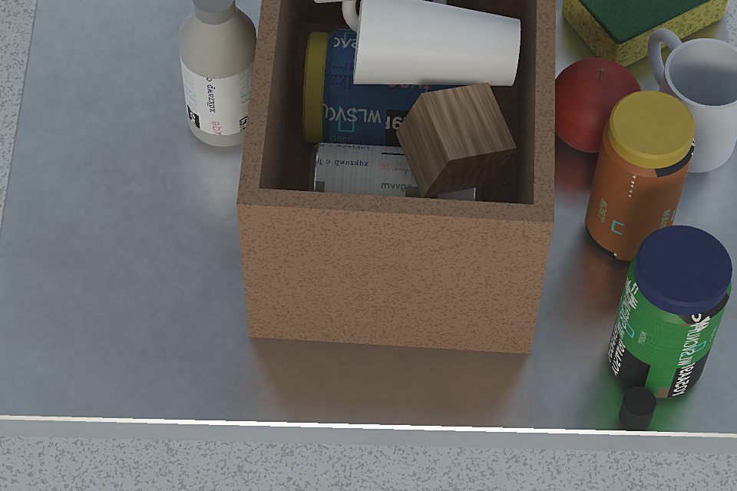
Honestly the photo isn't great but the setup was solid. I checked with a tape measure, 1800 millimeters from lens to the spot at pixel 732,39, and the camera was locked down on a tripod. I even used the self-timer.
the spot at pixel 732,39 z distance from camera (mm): 1800
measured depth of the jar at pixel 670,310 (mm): 880
